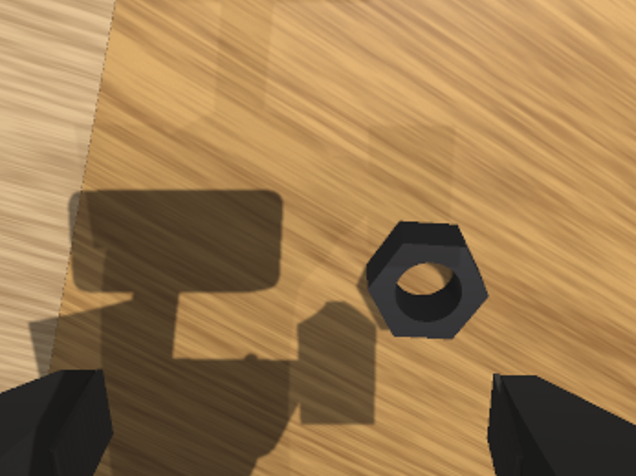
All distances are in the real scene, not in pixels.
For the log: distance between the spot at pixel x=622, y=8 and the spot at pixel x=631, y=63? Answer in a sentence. Measured point to point, the spot at pixel x=622, y=8 and the spot at pixel x=631, y=63 are 1.9 centimetres apart.
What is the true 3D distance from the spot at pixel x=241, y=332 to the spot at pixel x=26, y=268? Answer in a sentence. A straight line from the spot at pixel x=241, y=332 to the spot at pixel x=26, y=268 would be 8.6 centimetres long.
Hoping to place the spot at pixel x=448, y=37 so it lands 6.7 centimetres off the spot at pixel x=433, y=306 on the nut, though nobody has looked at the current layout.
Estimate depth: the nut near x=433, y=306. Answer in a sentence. Along the camera's viewing axis, the nut near x=433, y=306 is 26.9 centimetres out.
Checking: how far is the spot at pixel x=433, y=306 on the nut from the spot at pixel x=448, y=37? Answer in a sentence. The segment joining the spot at pixel x=433, y=306 on the nut and the spot at pixel x=448, y=37 has a length of 10 centimetres.
